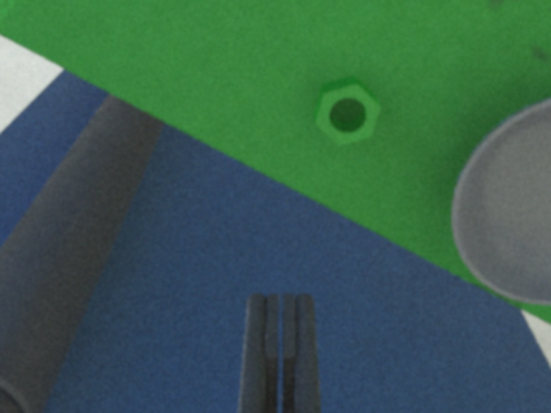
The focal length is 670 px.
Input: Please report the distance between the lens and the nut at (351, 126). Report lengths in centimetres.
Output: 38 cm
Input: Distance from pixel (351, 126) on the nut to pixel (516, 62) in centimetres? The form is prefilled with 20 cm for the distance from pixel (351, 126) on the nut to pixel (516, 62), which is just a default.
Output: 10 cm
